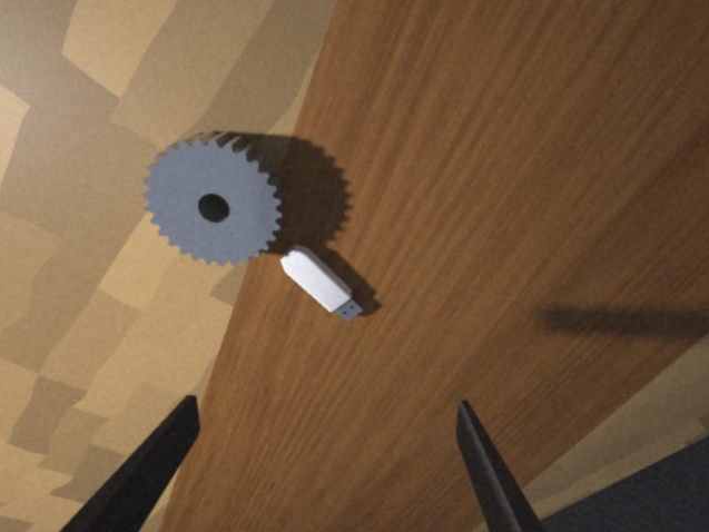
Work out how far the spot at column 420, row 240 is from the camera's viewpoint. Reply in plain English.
The distance from the camera to the spot at column 420, row 240 is 176 mm.
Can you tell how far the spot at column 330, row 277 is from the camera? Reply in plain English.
Measured from the camera, the spot at column 330, row 277 is 174 mm away.
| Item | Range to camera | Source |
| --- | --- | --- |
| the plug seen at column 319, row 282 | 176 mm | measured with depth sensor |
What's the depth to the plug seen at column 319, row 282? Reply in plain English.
Along the camera's viewing axis, the plug seen at column 319, row 282 is 176 mm out.
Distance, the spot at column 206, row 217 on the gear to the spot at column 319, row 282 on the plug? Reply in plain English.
The vector from the spot at column 206, row 217 on the gear to the spot at column 319, row 282 on the plug has a length of 62 mm.
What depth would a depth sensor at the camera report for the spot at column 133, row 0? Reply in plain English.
The distance between the lens and the spot at column 133, row 0 is 124 mm.
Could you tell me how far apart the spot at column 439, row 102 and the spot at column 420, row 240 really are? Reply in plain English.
As the crow flies, the spot at column 439, row 102 to the spot at column 420, row 240 is 65 mm.
